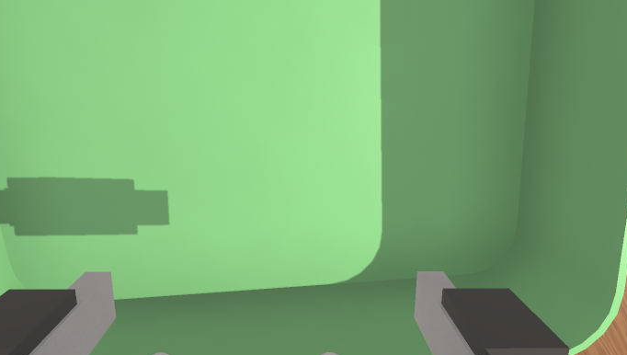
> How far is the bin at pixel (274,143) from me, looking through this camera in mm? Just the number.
216
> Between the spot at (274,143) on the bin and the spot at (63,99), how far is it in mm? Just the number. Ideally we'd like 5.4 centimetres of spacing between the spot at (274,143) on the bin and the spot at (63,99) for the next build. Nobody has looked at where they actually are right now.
106
